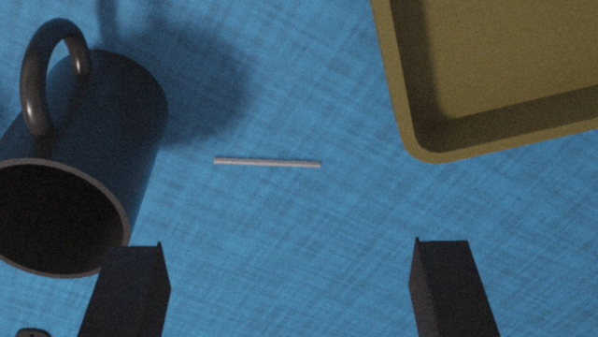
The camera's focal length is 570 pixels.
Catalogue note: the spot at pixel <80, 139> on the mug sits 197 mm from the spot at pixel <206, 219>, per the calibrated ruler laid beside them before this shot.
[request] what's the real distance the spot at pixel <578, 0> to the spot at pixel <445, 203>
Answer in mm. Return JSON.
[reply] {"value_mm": 193}
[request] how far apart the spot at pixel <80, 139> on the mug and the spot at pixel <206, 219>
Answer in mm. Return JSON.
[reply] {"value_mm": 197}
